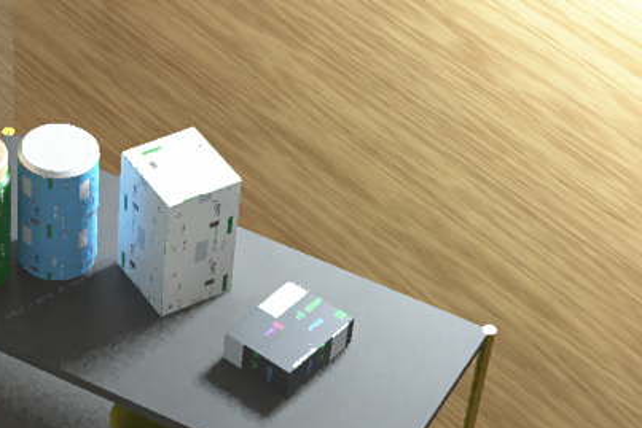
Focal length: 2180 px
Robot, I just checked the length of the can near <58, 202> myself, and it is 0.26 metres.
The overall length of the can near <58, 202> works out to 0.26 metres.
